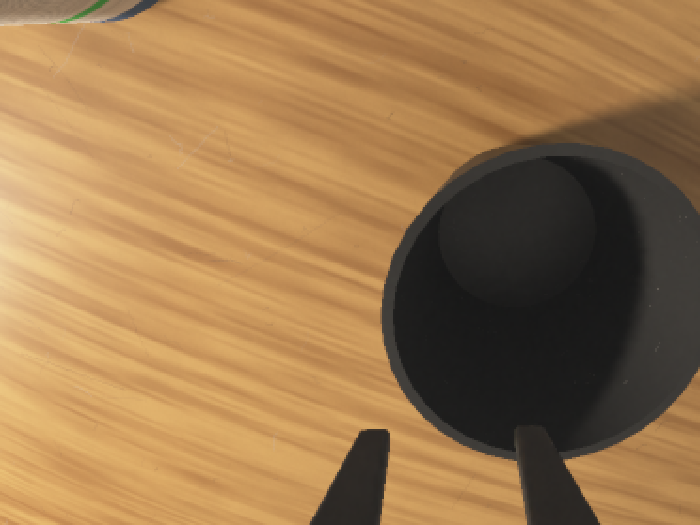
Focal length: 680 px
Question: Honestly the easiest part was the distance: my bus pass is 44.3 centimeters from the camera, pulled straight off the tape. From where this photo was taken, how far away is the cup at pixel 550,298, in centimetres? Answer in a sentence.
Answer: The z-distance from the camera to the cup at pixel 550,298 is 23.5 centimeters.

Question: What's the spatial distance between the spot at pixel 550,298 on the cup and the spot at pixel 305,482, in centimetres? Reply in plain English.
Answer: Straight-line distance, the spot at pixel 550,298 on the cup to the spot at pixel 305,482: 12.9 centimeters.

